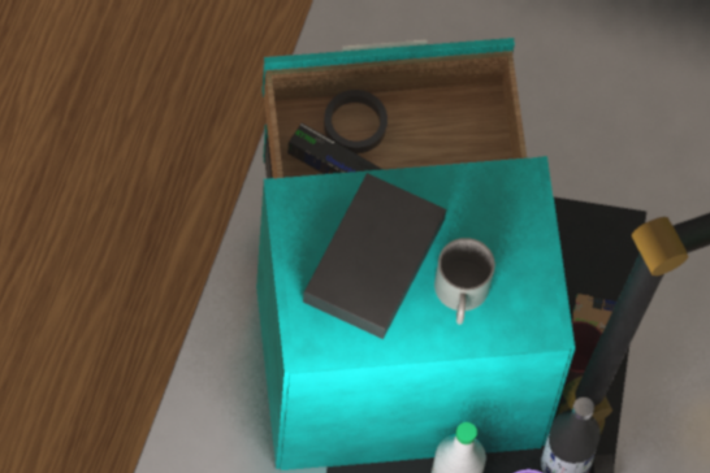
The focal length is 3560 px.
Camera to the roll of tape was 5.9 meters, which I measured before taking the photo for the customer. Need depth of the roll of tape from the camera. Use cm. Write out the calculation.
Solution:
Depth ≈ 590.0 cm (your figure)
So the depth is 590.0 cm.
